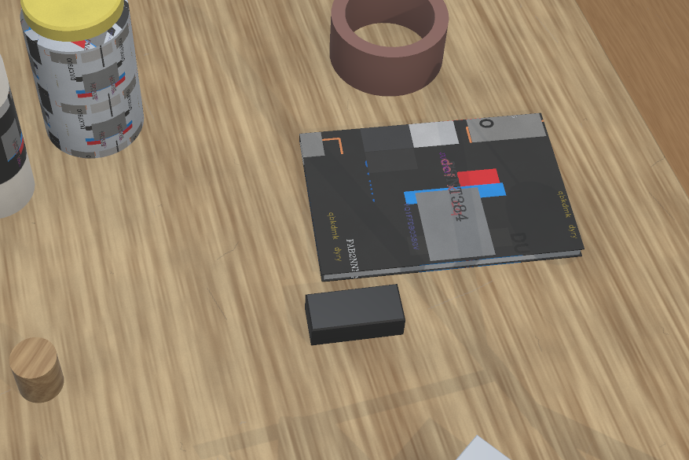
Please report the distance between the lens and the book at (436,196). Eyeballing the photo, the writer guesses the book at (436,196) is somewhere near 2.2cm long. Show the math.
Real span: about 20.3 cm
Edge pixels: (309, 207), (562, 183)
Span in the image = sqrt((562 - 309)^2 + (207 - 183)^2) = 254 px
Focal length: about 1220 px
Depth = focal length * real span / span in the image = 1220 * 20.3 / 254 = 97.5 cm
